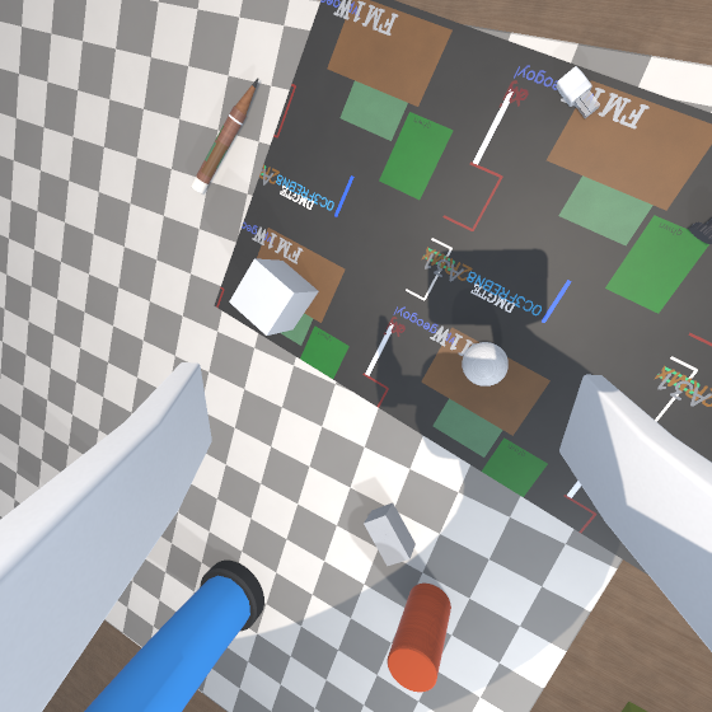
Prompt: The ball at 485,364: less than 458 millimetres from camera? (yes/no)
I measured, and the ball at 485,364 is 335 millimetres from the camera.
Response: yes

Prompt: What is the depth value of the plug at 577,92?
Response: The depth is 303 millimetres.

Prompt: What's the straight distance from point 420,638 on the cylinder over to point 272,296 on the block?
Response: 324 millimetres

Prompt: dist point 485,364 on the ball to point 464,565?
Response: I get 212 millimetres.

